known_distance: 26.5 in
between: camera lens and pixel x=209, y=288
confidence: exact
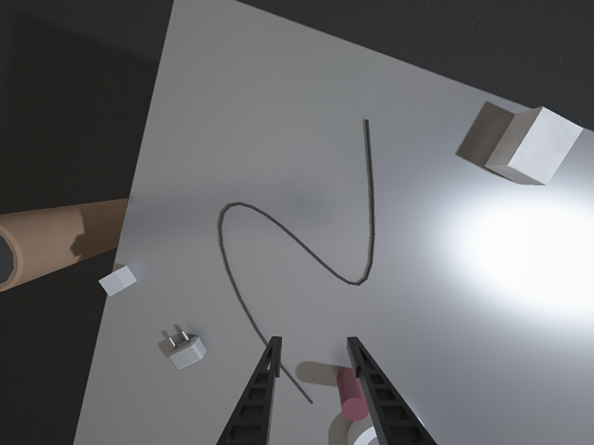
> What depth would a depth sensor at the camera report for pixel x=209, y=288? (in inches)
No need to estimate: it's 26.5 in.
